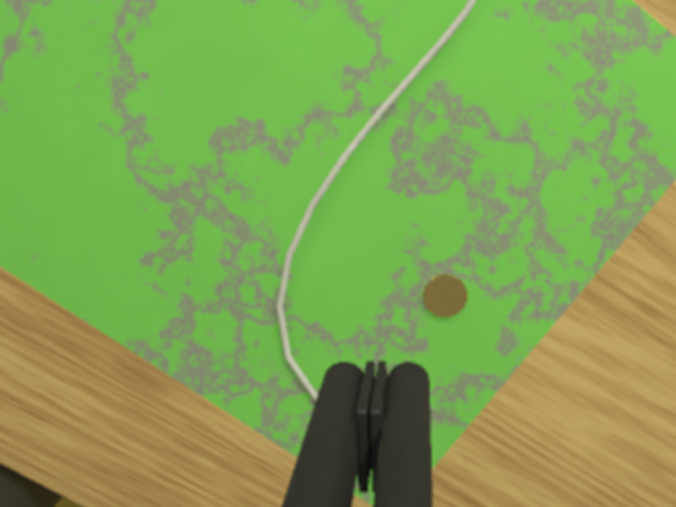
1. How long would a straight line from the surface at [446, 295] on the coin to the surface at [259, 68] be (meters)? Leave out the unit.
0.156
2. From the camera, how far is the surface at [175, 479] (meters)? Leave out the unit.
0.459
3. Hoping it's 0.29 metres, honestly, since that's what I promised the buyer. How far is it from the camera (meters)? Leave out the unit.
0.459
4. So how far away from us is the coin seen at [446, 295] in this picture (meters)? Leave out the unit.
0.408
